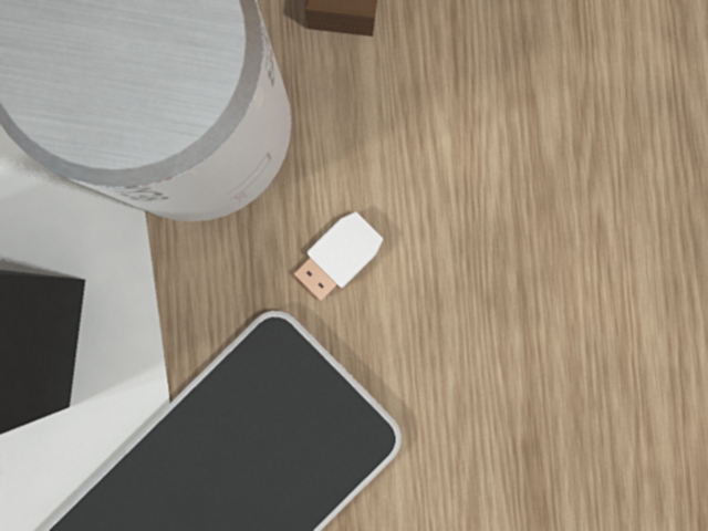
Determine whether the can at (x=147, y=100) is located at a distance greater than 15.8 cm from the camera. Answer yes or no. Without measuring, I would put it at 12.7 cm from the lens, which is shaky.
Yes.
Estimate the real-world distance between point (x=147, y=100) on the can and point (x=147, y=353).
13.4 cm.
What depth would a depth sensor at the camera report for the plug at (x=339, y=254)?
31.9 cm.
